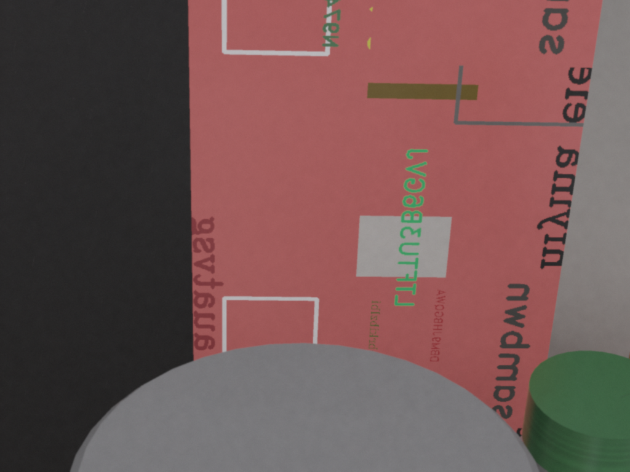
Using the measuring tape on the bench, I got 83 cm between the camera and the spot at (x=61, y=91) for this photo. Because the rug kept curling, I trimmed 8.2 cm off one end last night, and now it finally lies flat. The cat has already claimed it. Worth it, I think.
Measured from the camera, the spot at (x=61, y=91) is 83 cm away.
